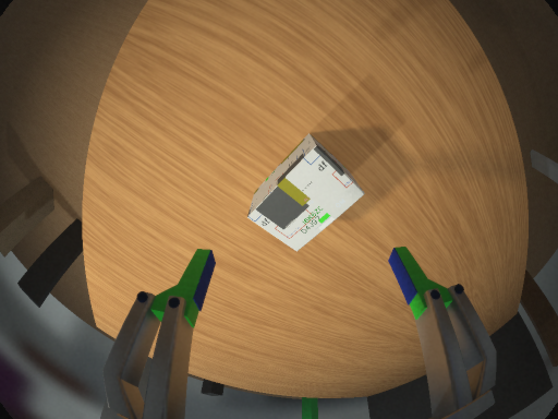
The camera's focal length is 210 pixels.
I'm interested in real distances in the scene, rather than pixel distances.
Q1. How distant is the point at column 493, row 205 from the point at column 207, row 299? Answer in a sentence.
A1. That's roughly 0.43 metres.

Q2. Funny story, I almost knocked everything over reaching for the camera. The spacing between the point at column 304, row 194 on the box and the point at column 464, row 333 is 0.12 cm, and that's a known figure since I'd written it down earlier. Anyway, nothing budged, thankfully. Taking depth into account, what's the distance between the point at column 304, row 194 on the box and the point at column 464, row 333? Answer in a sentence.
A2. I think there's been a mix-up: it looks like 0.12 metres, not 0.12 cm.

